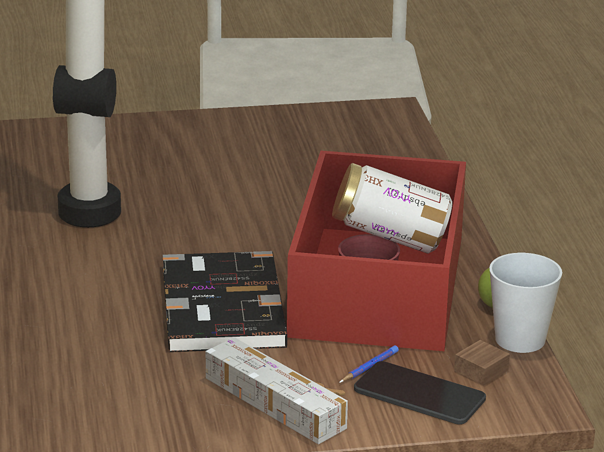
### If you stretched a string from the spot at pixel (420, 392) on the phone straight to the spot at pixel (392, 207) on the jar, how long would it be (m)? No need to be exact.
Just about 0.3 metres.

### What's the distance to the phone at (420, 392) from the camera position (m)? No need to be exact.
The phone at (420, 392) sits about 2.3 metres away.

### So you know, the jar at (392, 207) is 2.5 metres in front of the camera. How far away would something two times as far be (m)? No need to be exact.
That would be 5 metres.

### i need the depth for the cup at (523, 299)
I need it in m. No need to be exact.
2.4 metres from the camera.

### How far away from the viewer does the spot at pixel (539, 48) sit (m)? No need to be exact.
5.2 metres.

